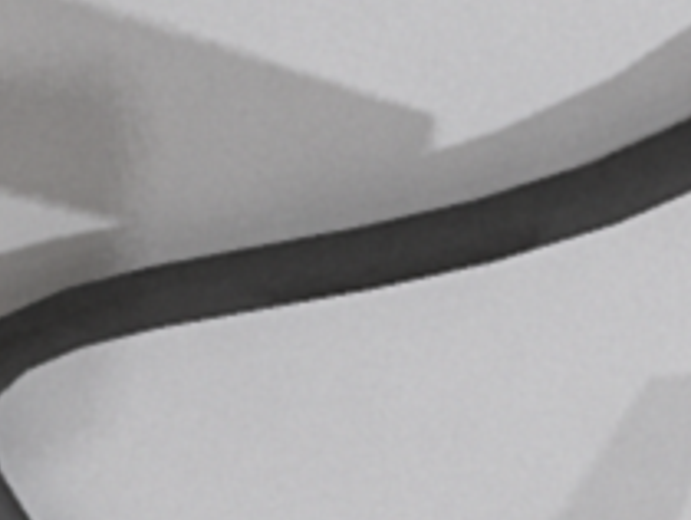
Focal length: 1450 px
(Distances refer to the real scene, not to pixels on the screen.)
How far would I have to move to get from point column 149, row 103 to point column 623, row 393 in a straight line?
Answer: 2.4 inches
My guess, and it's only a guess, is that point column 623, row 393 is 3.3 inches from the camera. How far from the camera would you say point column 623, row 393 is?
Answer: 6.3 inches
